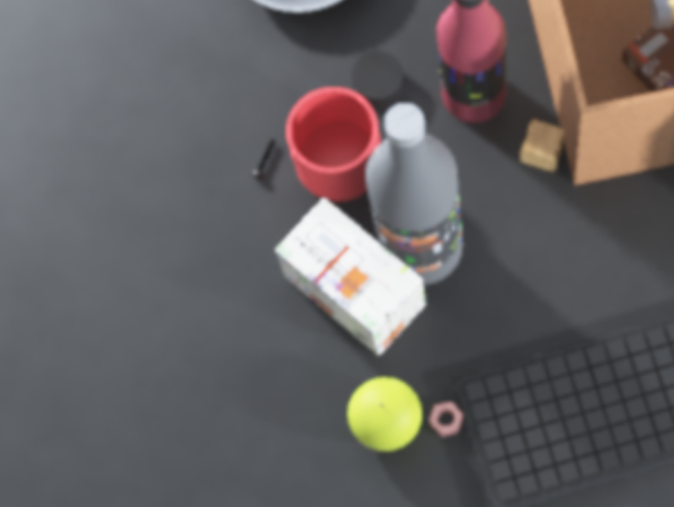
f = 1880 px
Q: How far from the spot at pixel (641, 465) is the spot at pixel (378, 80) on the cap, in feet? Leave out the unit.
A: 1.4
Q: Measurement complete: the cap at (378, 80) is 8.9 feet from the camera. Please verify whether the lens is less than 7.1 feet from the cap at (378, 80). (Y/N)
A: N
